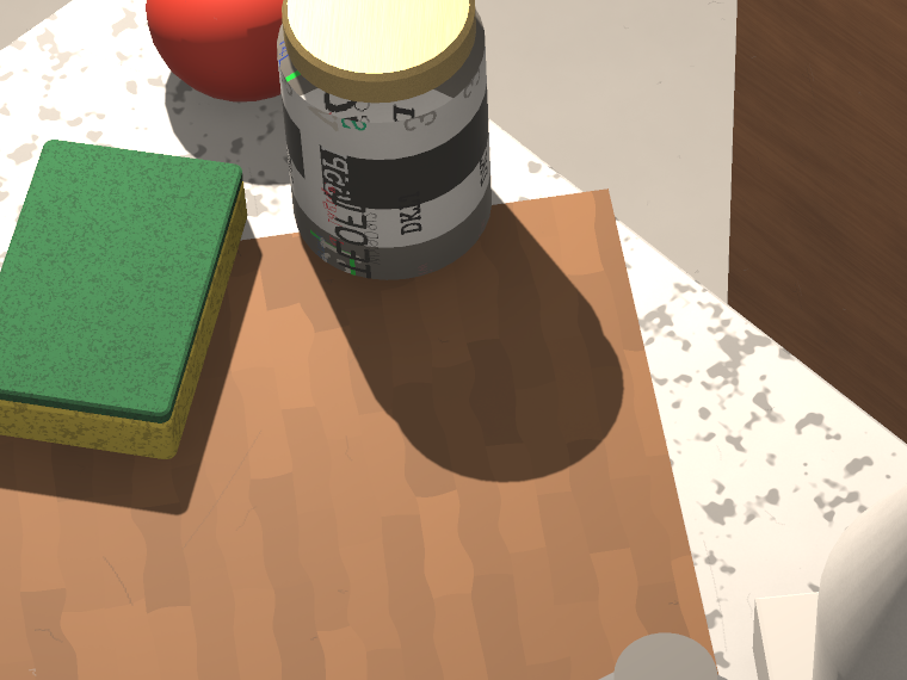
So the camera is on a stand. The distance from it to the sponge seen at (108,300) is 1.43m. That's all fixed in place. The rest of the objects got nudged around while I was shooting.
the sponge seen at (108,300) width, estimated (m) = 0.08
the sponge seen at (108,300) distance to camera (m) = 1.43
